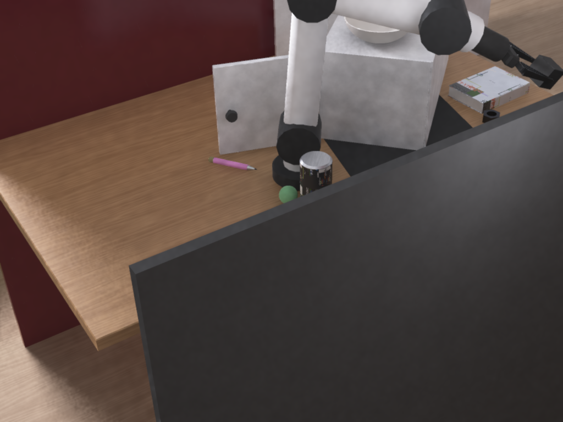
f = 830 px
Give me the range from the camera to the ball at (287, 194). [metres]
approximately 1.72 m
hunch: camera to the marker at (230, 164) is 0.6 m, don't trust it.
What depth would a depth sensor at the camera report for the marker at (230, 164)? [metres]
approximately 1.86 m
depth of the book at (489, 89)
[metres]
approximately 2.07 m
